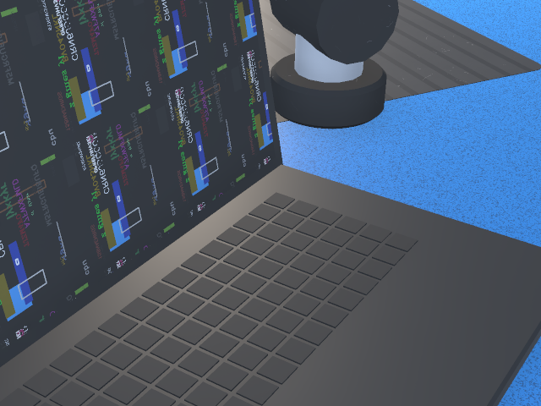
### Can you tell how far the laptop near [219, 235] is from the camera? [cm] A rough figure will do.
60 centimetres

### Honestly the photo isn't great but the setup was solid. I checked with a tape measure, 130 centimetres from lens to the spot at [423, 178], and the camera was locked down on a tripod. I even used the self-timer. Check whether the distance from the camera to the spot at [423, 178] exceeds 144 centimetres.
Nope

